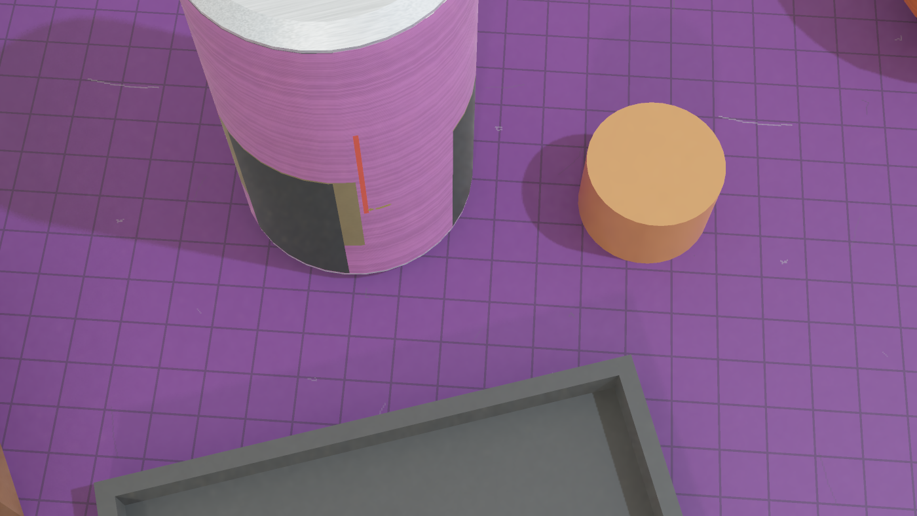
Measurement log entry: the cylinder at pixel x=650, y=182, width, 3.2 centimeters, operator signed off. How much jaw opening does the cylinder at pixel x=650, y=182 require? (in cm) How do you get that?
True size = 3.2 cm (as stated)
No estimate is needed, so the answer is 3.2 cm.
